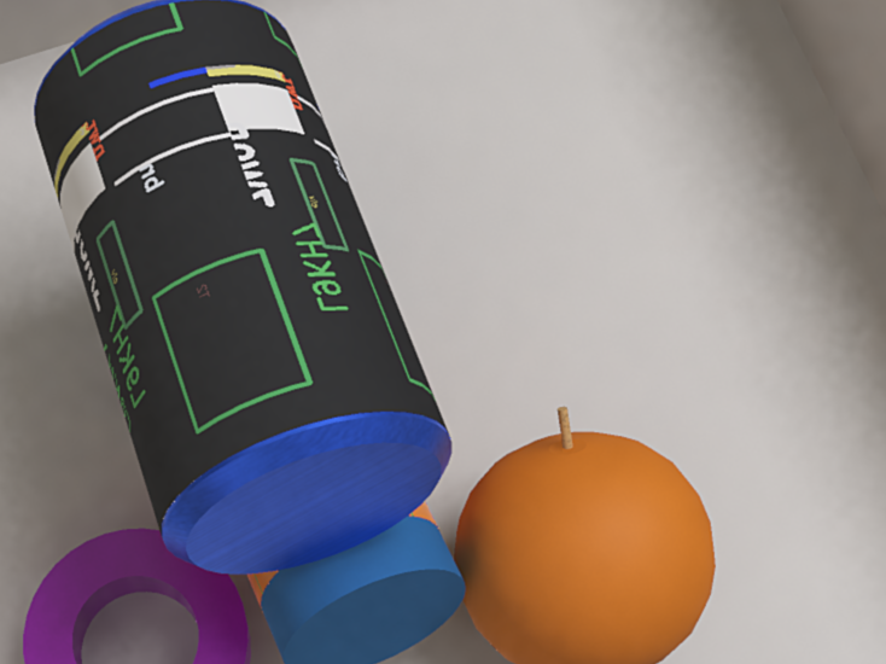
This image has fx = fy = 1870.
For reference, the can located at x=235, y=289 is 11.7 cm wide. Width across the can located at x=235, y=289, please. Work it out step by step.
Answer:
Physical size = 11.7 cm (as stated)
So the width is 11.7 cm.
